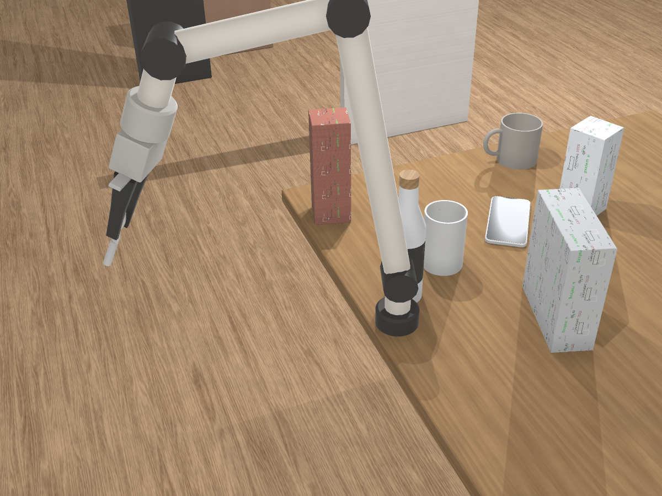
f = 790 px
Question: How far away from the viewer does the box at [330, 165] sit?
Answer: About 141.9 centimeters.

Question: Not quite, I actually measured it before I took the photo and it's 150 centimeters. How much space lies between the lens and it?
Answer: 150 centimeters.

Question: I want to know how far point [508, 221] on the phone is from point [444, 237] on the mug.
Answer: About 23.1 centimeters.

